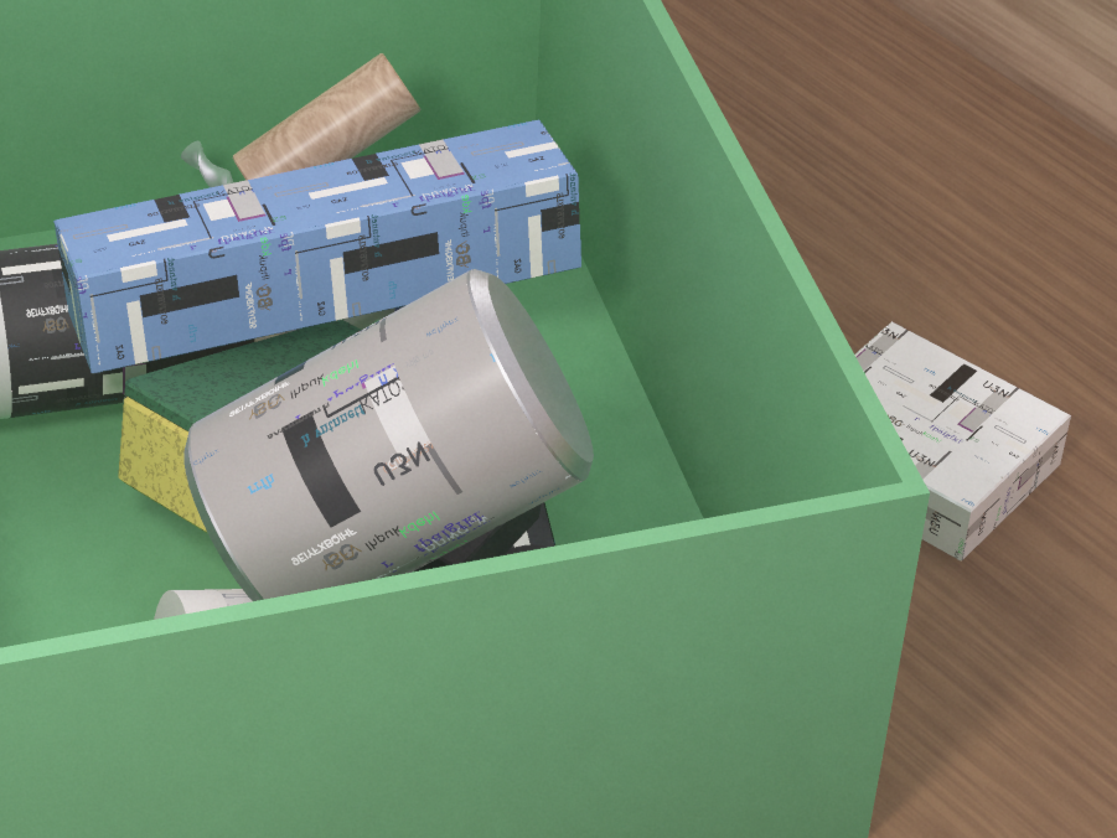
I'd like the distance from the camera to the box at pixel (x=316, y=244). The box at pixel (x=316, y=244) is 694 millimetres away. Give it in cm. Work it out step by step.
Depth ≈ 69.4 cm (as stated)
Answer: 69.4 cm
